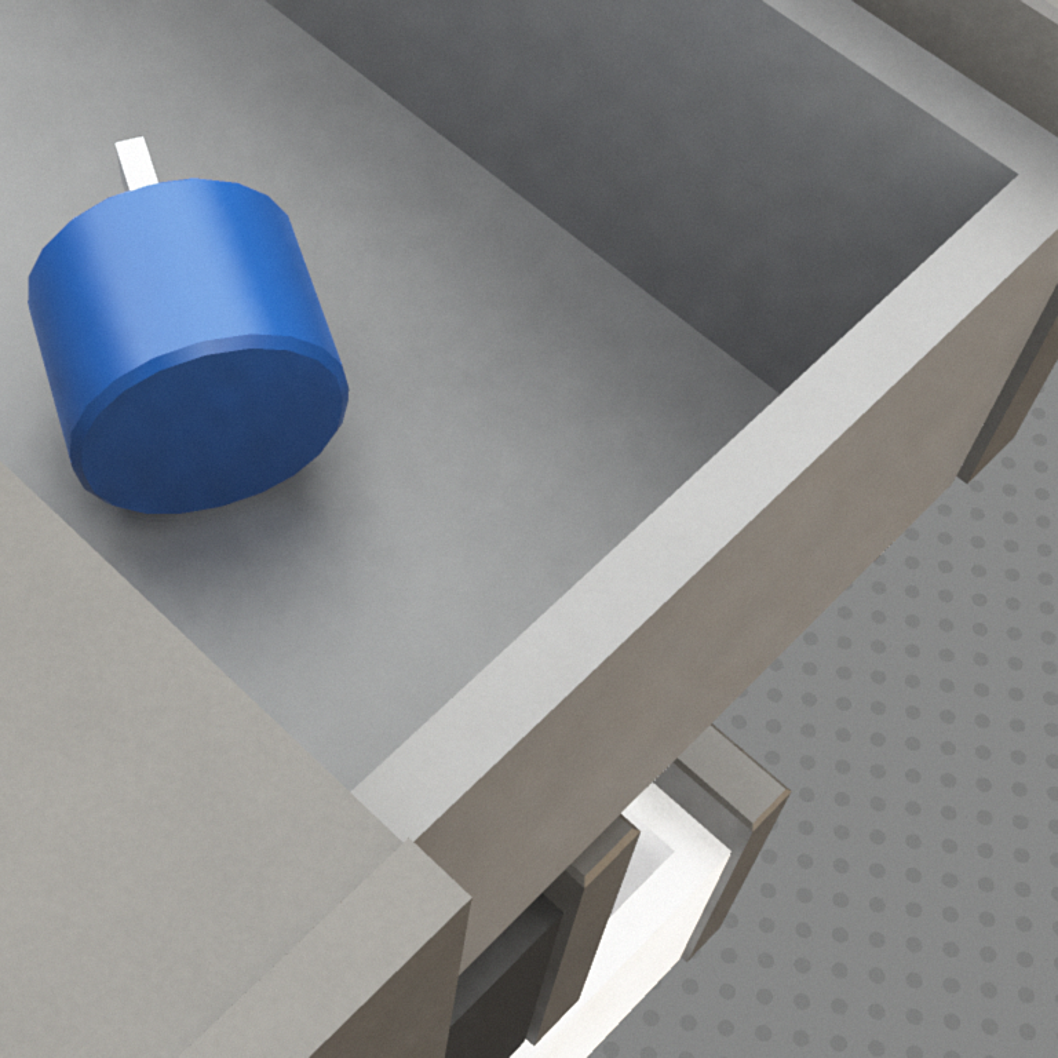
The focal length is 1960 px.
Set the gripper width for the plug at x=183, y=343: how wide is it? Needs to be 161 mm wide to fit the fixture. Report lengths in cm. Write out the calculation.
Distance from the camera ≈ 26.8 cm
Opposite edges: (43, 358), (313, 285)
Size in pixels = sqrt((313 - 43)^2 + (358 - 285)^2) = 280 px
Real size = distance from the camera * size in pixels / focal length = 26.8 * 280 / 1960 = 3.8 cm
